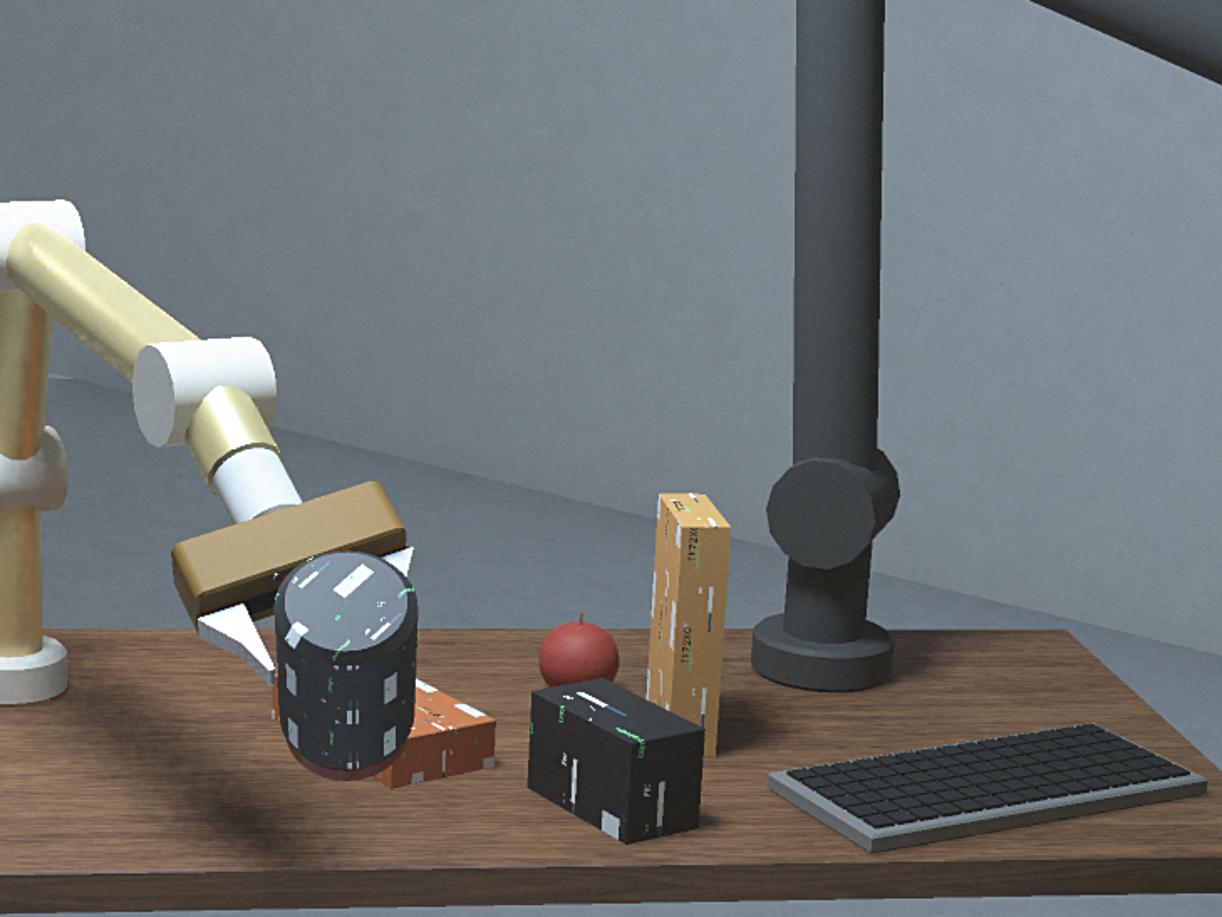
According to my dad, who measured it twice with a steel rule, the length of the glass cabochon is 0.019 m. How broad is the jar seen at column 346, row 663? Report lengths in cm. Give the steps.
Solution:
Depth ≈ 141.8 cm
Edge pixels: (277, 666), (414, 666)
Apparent size = 414 − 277 = 137 px
Focal length ≈ 2500 px
Actual size = depth × apparent size / focal length = 141.8 × 137 / 2500 = 7.8 cm
